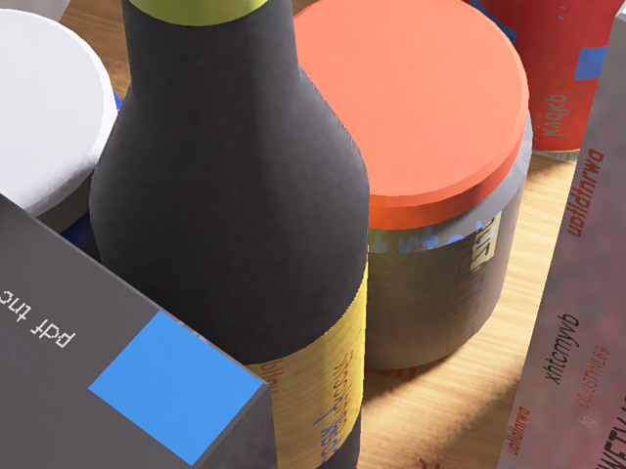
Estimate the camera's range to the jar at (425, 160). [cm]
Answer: 36.5
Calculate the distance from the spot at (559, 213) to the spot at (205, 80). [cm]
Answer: 23.9
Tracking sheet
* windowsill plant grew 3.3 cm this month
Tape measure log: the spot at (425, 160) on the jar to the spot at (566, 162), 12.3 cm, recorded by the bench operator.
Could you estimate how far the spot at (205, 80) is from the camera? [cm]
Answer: 24.5
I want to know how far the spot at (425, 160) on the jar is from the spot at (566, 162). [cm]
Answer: 12.3
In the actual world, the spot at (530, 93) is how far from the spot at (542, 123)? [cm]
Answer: 1.5
